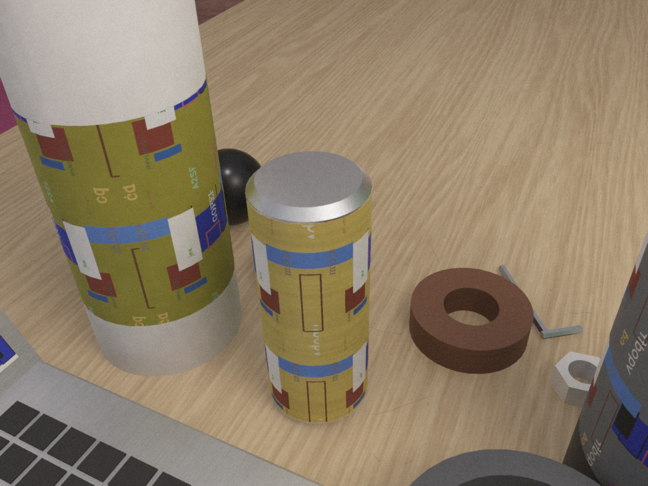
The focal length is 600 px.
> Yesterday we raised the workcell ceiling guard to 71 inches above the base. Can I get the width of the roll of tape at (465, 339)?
2.6 inches
